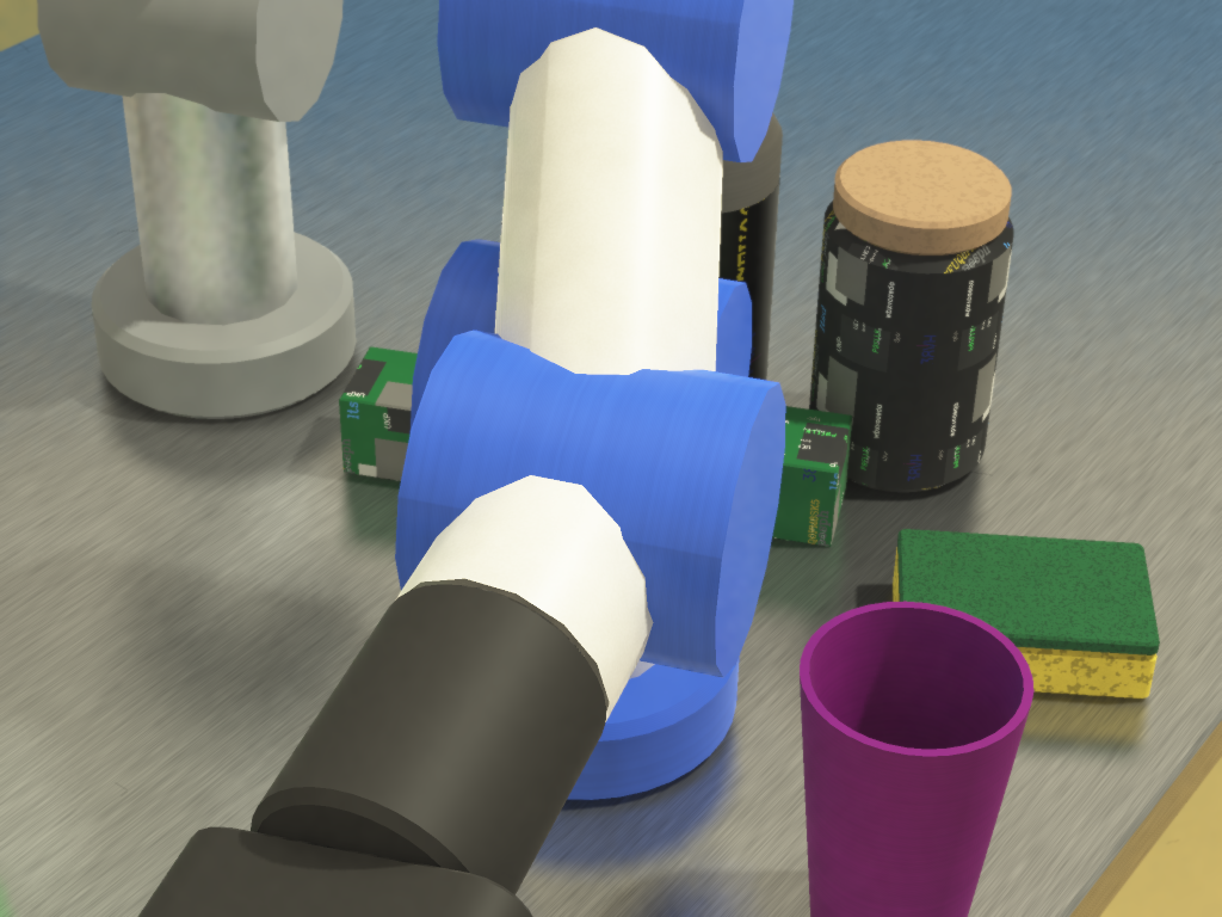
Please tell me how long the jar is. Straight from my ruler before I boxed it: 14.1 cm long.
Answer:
14.1 cm
